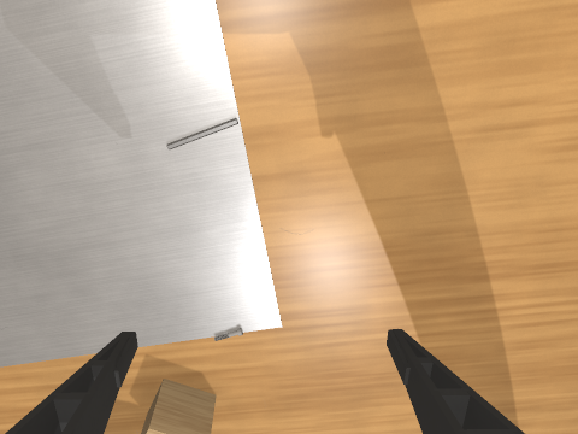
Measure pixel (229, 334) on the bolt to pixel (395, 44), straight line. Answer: 195 mm
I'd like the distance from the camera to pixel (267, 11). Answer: 189 mm
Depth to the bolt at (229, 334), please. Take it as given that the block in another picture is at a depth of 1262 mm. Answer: 261 mm
